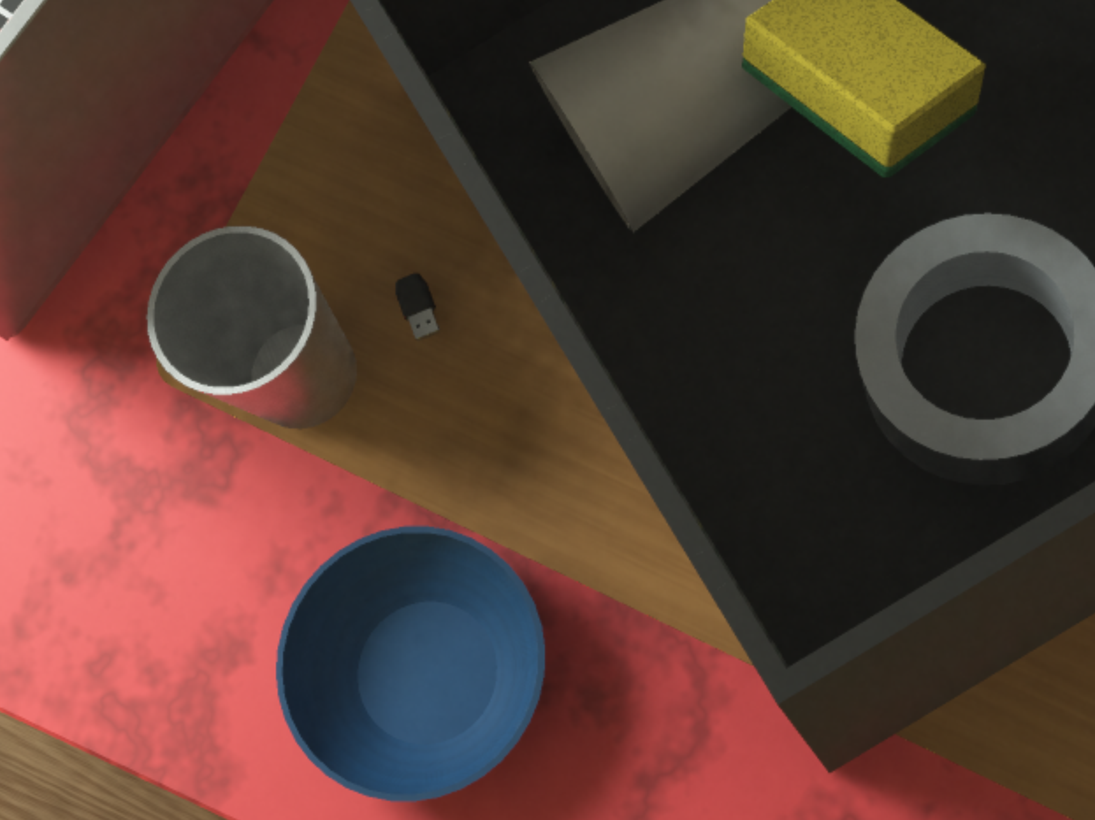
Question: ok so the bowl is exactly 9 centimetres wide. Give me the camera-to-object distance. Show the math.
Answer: Actual size = 9.0 cm, as given
Edges: (276, 663), (543, 663)
Size in the image = 543 - 276 = 267 px
Focal length ≈ 2290 px
Depth = focal length · actual size / size in the image = 2290 · 9.0 / 267 = 77.2 cm
